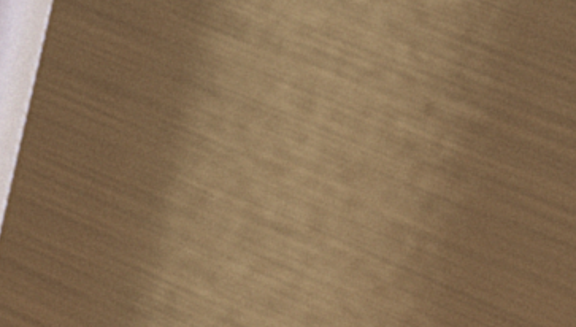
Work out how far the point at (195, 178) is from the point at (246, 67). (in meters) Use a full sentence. Measured in 3D, the distance from the point at (195, 178) to the point at (246, 67) is 0.015 metres.
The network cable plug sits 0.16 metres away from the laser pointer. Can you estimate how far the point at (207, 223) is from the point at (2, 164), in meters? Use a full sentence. Measured in 3D, the distance from the point at (2, 164) to the point at (207, 223) is 0.032 metres.
